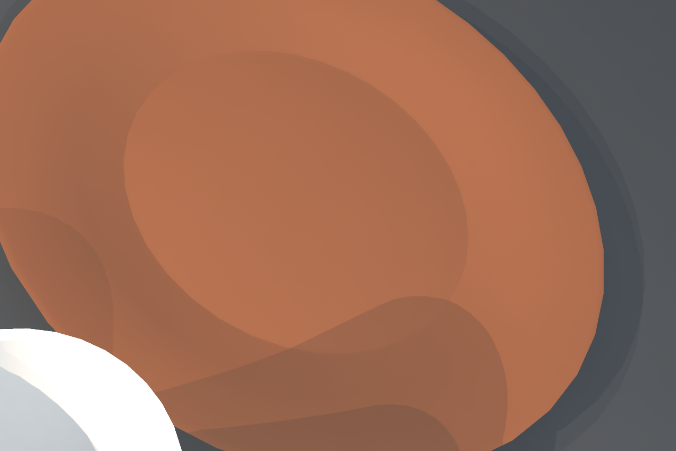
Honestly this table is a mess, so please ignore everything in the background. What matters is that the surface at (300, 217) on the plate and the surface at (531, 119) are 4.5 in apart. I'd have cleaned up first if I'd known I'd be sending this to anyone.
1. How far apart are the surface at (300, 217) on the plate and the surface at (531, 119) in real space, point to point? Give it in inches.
4.5 in
